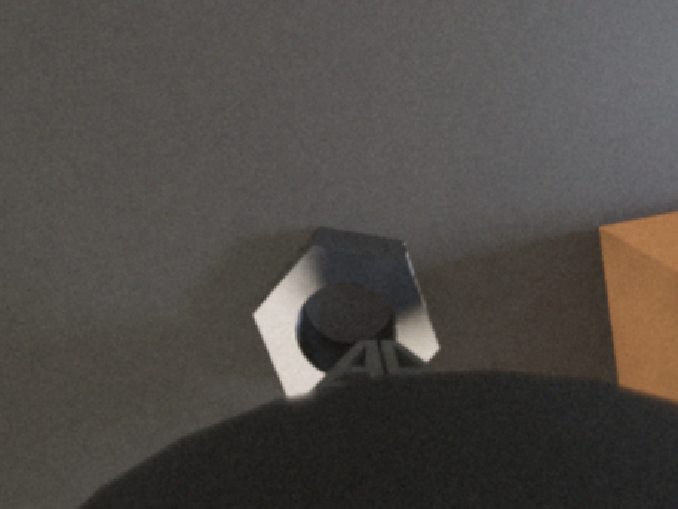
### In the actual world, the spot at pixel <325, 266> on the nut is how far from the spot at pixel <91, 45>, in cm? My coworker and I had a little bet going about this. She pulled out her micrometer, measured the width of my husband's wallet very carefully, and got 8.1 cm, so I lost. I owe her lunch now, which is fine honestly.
8 cm

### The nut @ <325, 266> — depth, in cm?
13 cm

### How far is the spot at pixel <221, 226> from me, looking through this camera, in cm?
15 cm

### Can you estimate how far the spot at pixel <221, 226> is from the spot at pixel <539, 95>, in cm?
9 cm

